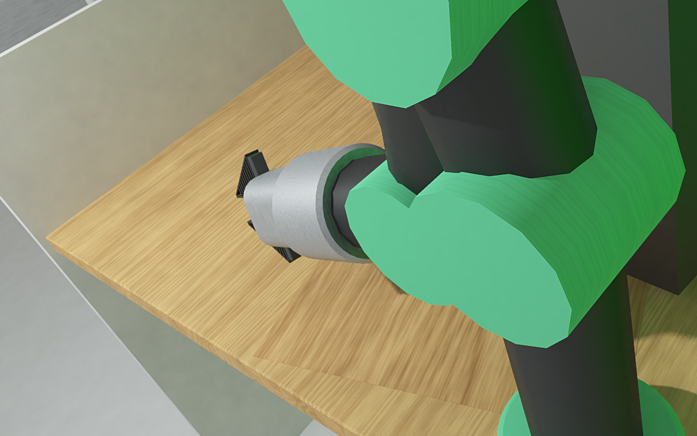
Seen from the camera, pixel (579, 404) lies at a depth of 11 in.
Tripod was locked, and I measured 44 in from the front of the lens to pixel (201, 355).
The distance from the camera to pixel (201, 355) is 44 in.
